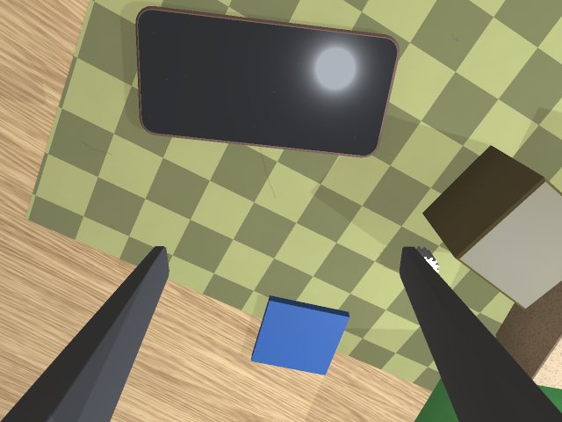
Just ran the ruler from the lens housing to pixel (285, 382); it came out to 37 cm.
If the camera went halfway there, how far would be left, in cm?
Going by the figure you gave, it's 18.5 centimetres.

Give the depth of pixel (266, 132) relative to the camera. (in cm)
25.9 centimetres.

